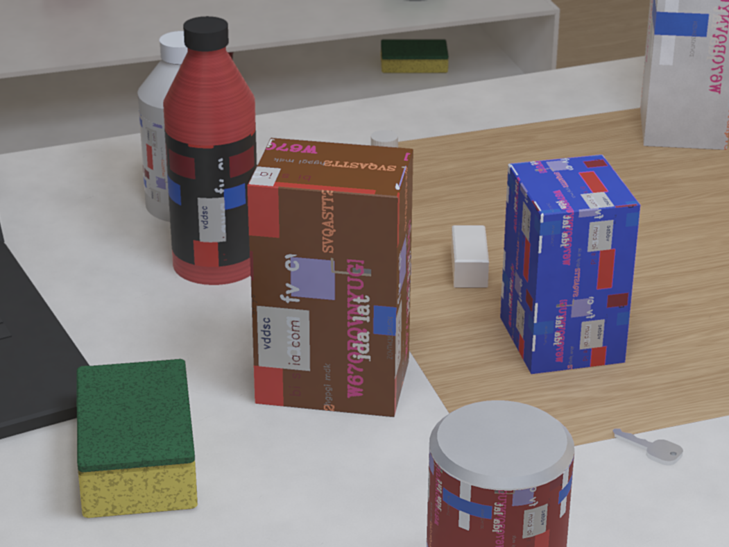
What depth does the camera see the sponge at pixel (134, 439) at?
It's 98.9 cm away.

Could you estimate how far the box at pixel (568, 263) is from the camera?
About 107.9 cm from the camera.

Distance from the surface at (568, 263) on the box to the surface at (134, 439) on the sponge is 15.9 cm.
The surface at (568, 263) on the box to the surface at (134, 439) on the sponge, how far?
Straight line: 15.9 cm.

